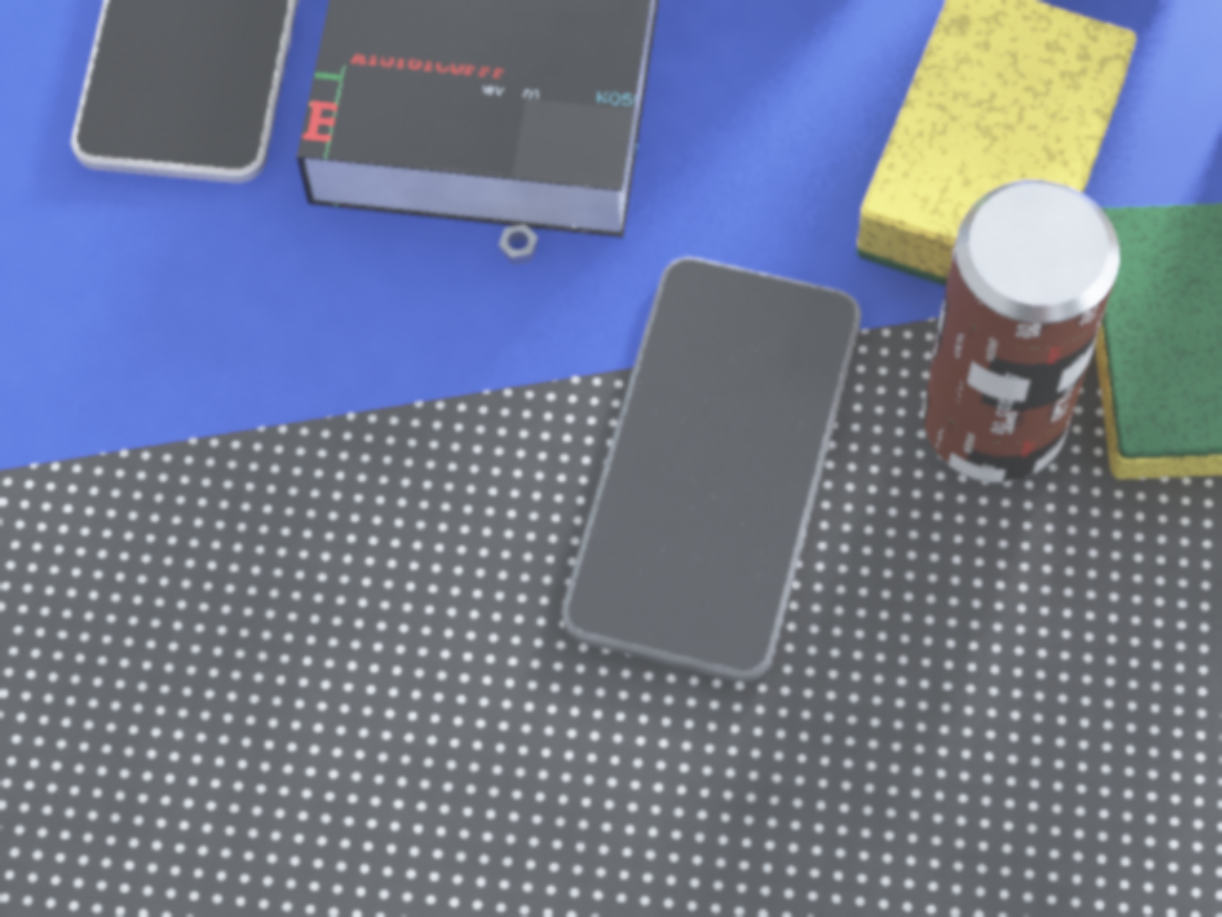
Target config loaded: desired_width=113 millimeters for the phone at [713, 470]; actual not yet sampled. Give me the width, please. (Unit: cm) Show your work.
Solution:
Distance from the camera ≈ 97.8 cm
Edge pixels: (614, 441), (813, 493)
Size in the image = √((813 − 614)² + (493 − 441)²) = 206 px
Focal length ≈ 2690 px
Actual size = distance from the camera × size in the image / focal length = 97.8 × 206 / 2690 = 7.5 cm
